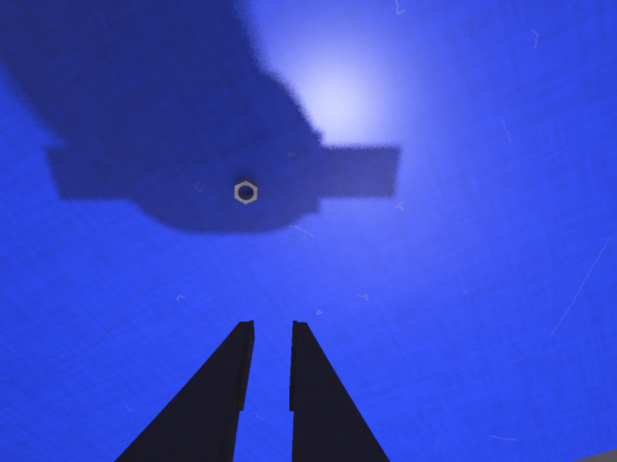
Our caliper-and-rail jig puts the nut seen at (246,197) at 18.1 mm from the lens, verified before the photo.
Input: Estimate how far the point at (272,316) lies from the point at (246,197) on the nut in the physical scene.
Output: 7.1 cm.
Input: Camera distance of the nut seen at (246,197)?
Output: About 18.1 cm, going by the photo. Is 18.1 mm a typo?
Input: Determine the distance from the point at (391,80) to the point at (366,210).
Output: 5.7 cm.
